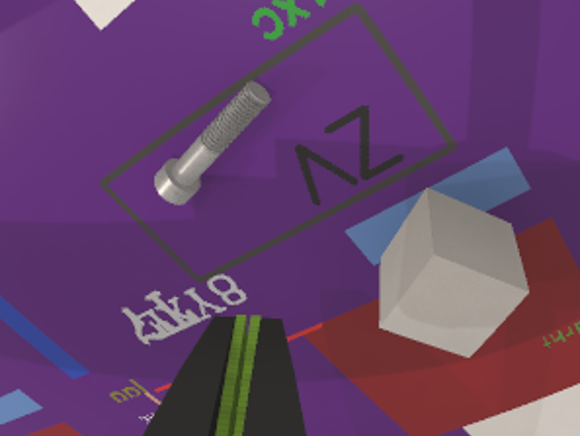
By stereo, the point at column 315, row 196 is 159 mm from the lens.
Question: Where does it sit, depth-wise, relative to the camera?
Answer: The stated value is 159 mm.

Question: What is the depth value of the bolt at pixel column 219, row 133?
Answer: 141 mm.

